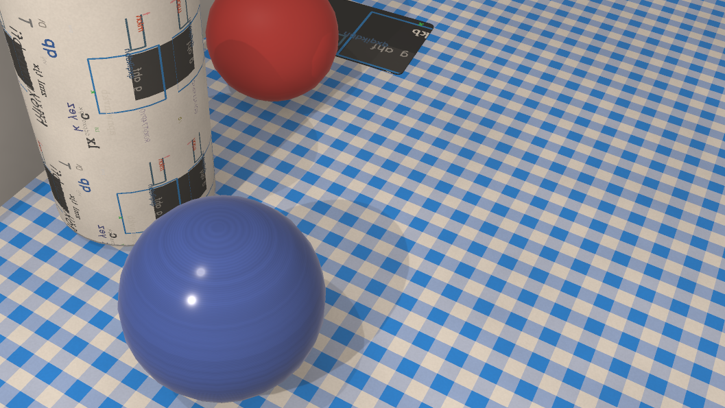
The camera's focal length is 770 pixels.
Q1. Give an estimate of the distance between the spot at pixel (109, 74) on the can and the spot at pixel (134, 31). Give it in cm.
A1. 1.7 centimetres

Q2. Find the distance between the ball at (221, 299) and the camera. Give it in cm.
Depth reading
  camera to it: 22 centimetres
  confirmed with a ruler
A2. 22 centimetres

